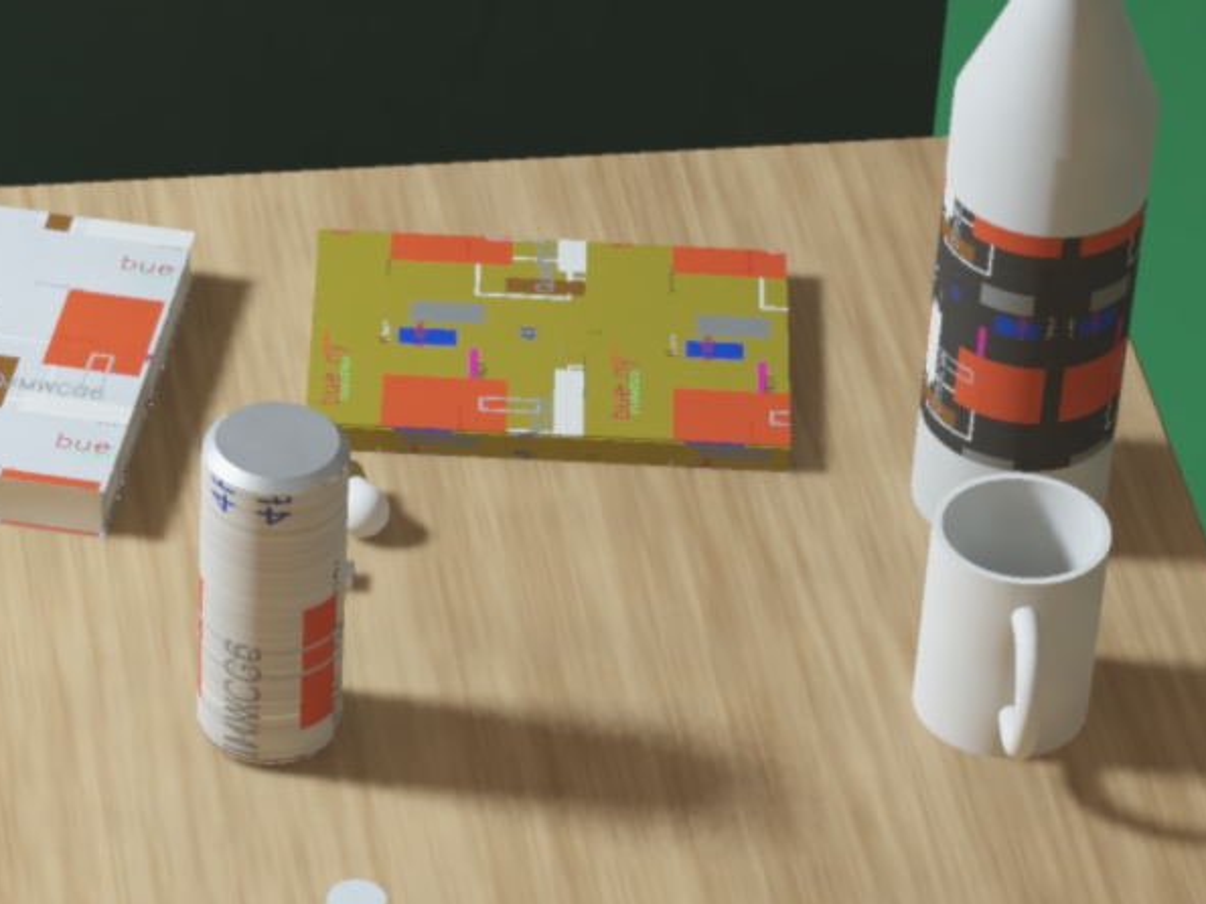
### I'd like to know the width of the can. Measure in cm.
5 centimetres

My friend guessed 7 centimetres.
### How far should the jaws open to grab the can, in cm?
5 centimetres

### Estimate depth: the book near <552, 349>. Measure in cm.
251 centimetres

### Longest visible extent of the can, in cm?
14 centimetres

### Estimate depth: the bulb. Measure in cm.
242 centimetres

